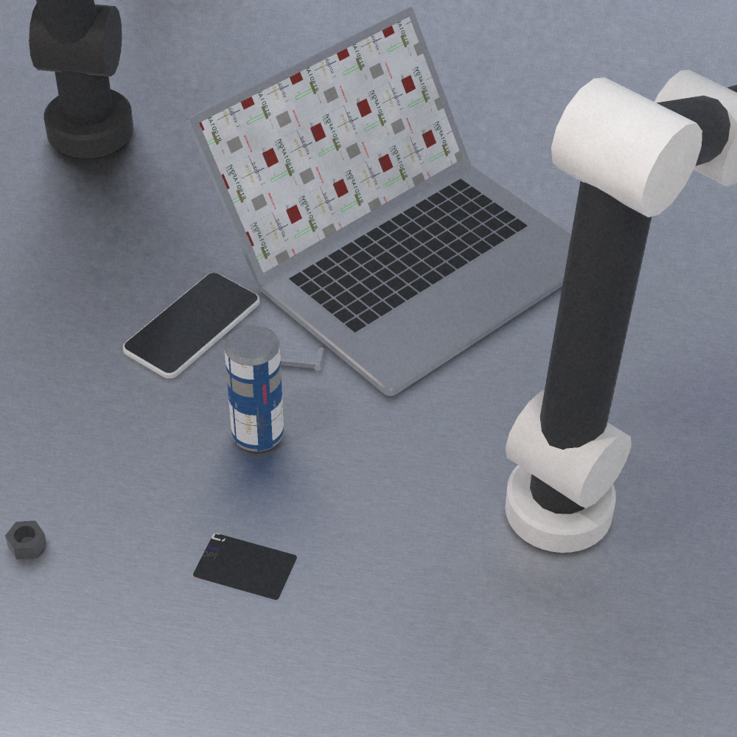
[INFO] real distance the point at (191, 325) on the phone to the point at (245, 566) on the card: 1.1ft
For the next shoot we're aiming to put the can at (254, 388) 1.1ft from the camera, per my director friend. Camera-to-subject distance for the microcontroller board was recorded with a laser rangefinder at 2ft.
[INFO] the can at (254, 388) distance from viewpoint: 4.9ft
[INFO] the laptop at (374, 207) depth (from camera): 5.9ft
